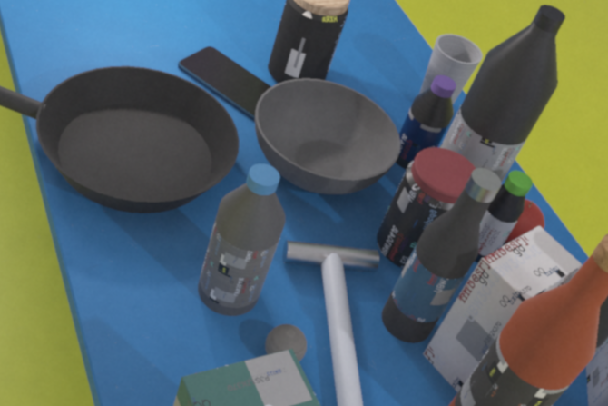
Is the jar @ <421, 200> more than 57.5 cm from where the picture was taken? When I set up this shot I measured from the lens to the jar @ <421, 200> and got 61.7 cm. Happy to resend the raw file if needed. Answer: yep
